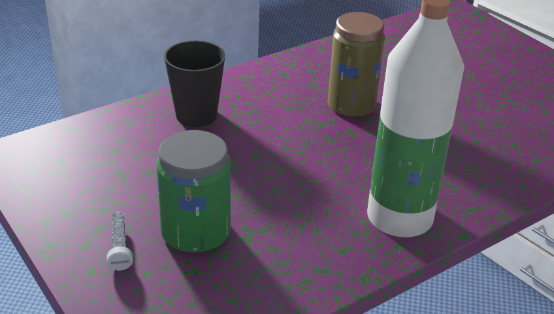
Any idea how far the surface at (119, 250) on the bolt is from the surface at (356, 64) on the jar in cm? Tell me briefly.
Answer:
About 45.5 cm, straight-line.
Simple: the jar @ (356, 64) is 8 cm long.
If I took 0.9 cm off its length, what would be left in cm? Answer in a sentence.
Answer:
That comes to 7.1 cm.
